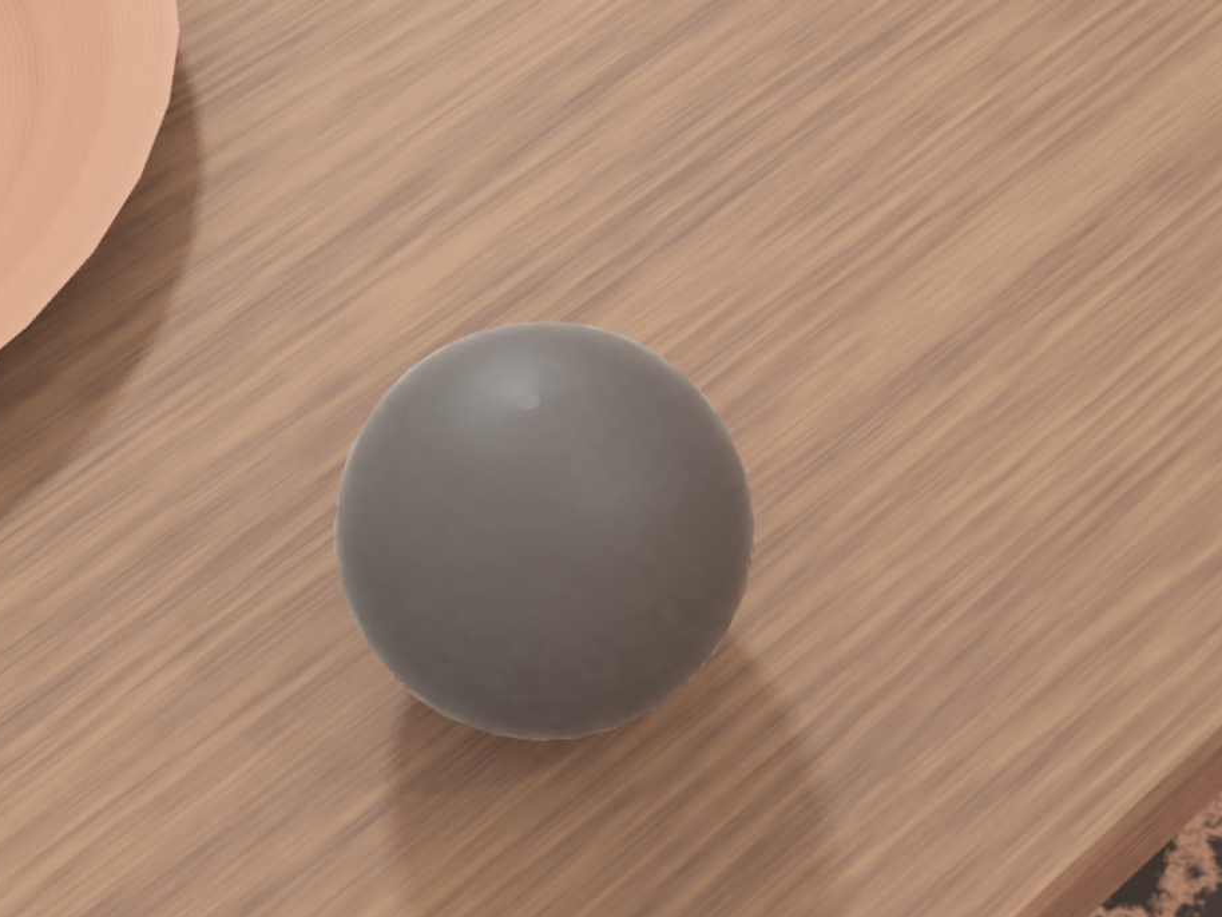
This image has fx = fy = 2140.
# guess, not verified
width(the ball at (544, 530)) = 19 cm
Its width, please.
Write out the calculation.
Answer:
Depth: about 32.9 cm
Opposite edges: (342, 581), (747, 480)
Size in pixels = sqrt((747 - 342)^2 + (581 - 480)^2) = 417 px
True size = depth * size in pixels / focal length = 32.9 * 417 / 2140 = 6.4 cm
